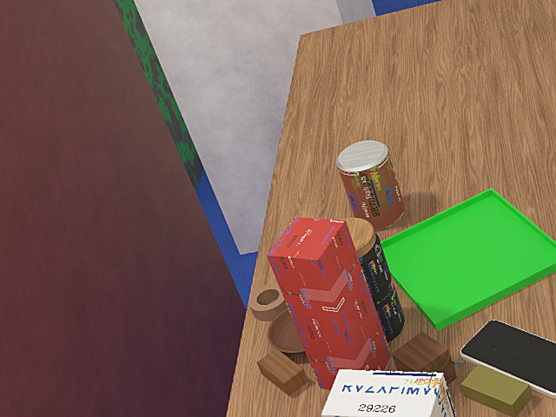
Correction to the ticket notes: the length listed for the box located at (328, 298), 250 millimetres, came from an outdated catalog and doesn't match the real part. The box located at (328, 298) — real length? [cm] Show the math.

Depth: about 116.5 cm
Edge pixels: (298, 217), (354, 369)
Size in pixels = sqrt((354 - 298)^2 + (369 - 217)^2) = 162 px
Focal length: about 1030 px
Real size = depth * size in pixels / focal length = 116.5 * 162 / 1030 = 18.3 cm
